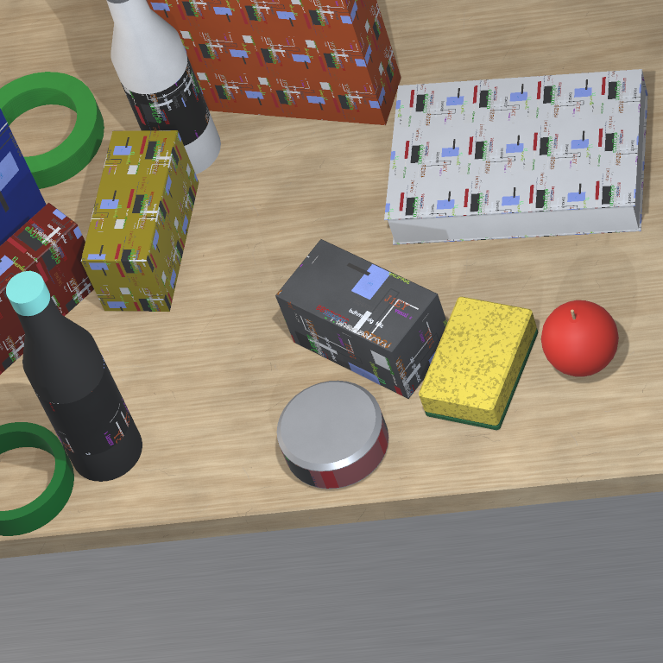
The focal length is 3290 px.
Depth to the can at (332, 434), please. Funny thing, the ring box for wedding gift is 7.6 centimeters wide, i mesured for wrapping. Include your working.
Real size ≈ 8.4 cm
Edges: (282, 453), (382, 416)
Size in pixels = √((382 − 282)² + (453 − 416)²) = 107 px
Depth = focal length × real size ÷ size in pixels = 3290 × 8.4 ÷ 107 = 258.3 cm
